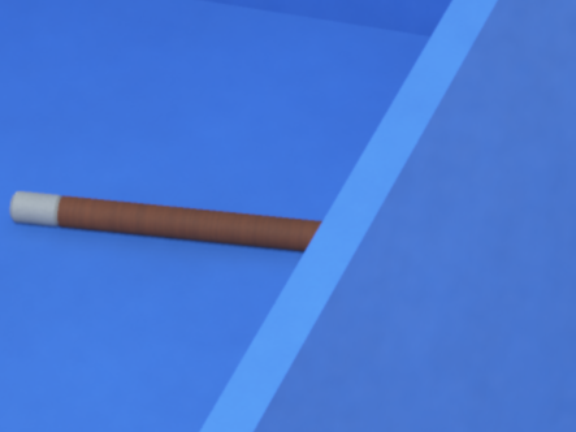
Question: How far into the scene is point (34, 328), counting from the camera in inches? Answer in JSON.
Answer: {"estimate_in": 34.1}

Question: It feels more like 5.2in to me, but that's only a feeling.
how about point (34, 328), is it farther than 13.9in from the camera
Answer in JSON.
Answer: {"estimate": true}

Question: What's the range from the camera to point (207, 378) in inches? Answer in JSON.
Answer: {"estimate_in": 33.3}

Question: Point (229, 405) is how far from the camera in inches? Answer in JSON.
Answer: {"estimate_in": 19.6}

